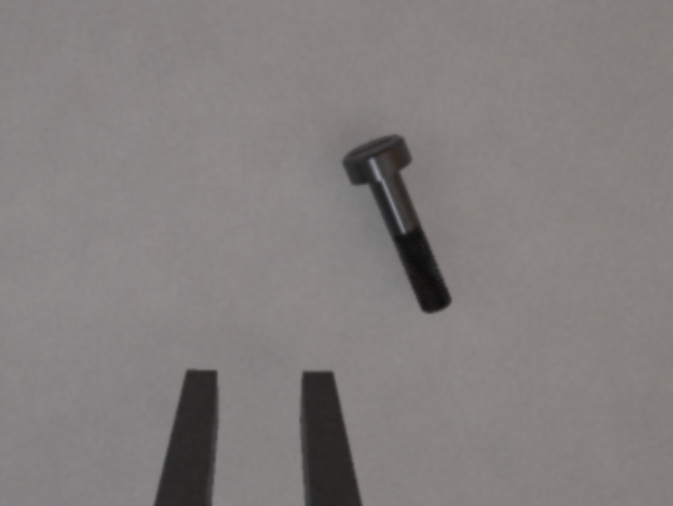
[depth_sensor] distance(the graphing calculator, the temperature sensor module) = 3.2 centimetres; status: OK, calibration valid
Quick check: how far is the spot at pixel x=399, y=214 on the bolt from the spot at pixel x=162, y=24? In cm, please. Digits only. 5.3
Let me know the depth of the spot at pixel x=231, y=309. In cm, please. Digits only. 13.2
